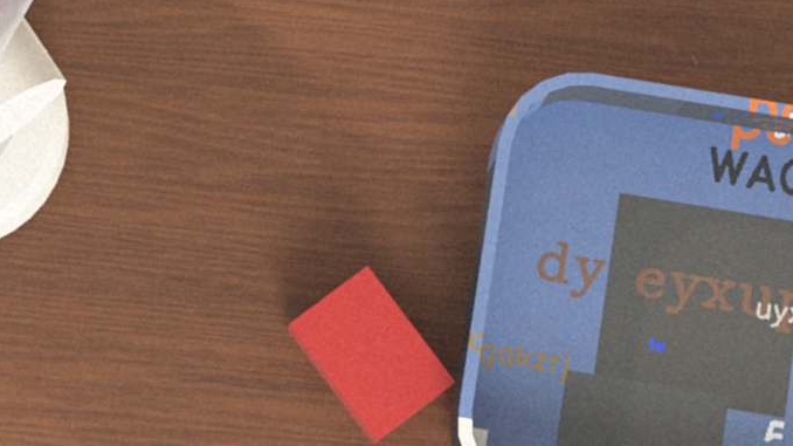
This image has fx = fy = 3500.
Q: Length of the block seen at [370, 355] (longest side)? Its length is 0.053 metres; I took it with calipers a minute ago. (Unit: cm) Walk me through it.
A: Real size ≈ 5.3 cm, as given
There's nothing to calculate: the length is 5.3 cm.
